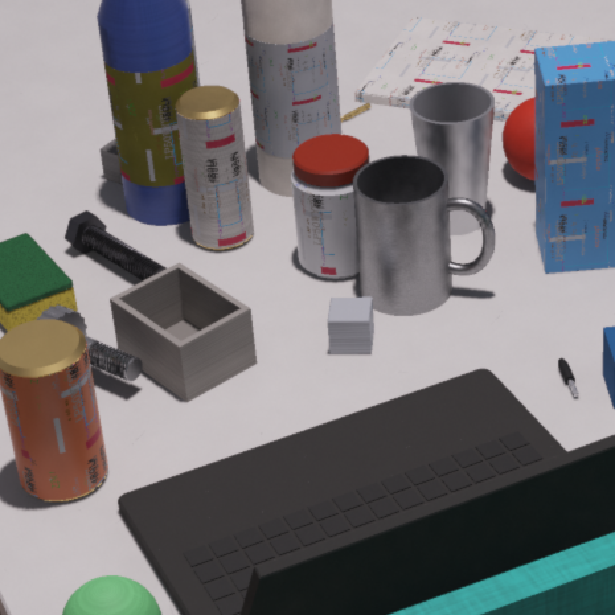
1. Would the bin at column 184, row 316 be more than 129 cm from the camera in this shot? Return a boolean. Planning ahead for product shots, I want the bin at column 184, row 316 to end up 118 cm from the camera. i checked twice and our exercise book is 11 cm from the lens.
True
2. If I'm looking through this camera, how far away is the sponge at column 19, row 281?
160 cm
